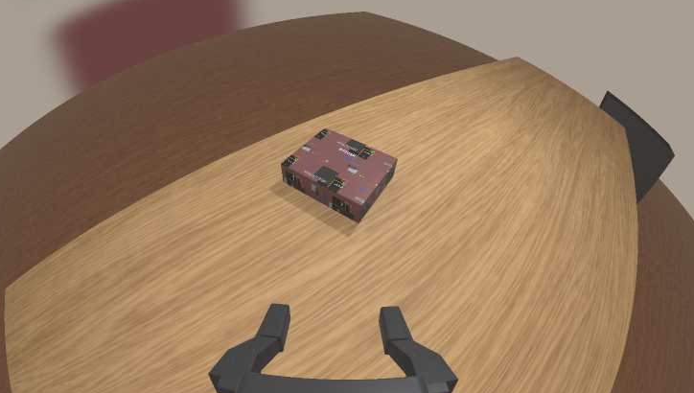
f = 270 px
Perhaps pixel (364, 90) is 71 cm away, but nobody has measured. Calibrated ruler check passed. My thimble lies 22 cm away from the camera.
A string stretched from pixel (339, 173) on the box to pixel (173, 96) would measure 262 cm.
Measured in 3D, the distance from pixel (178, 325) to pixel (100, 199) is 177 cm.
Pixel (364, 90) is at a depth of 224 cm.
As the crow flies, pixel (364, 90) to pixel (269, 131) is 98 cm.
